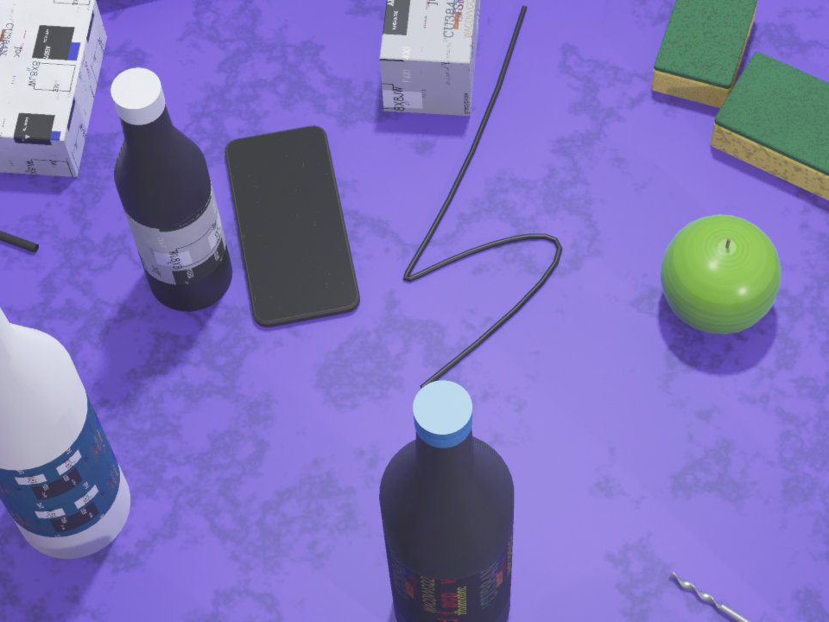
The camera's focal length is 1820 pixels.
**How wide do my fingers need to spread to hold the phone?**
75 mm, roughly.

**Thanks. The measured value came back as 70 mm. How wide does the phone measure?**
Using the given value, 70 mm.

